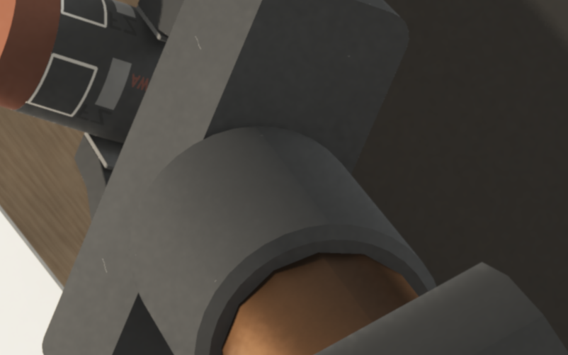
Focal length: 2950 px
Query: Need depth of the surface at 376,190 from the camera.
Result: 212.4 centimetres
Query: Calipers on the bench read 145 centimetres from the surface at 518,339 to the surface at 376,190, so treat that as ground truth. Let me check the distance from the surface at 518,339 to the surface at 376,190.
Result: 145 centimetres
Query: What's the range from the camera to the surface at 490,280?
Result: 69.1 centimetres
